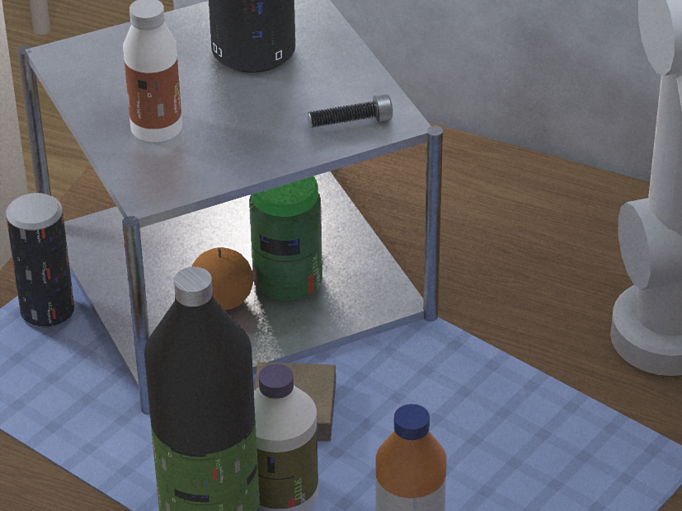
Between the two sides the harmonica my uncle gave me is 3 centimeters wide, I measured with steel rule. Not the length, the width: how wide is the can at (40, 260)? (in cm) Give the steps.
Distance ≈ 214.0 cm
Edges: (13, 264), (67, 256)
Span in the image = √((67 - 13)² + (264 - 256)²) = 55 px
Focal length ≈ 2240 px
Real span = distance × span in the image / focal length = 214.0 × 55 / 2240 = 5.3 cm
